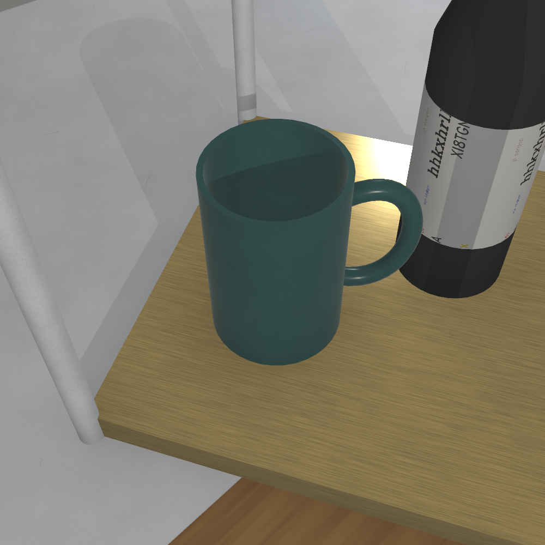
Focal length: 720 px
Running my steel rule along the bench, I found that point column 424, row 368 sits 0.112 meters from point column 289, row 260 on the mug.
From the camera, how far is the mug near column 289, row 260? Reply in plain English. Measured from the camera, the mug near column 289, row 260 is 0.322 meters away.
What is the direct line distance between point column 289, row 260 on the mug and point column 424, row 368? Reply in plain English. The segment joining point column 289, row 260 on the mug and point column 424, row 368 has a length of 0.112 meters.
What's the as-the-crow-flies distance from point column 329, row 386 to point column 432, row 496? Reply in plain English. As the crow flies, point column 329, row 386 to point column 432, row 496 is 0.075 meters.
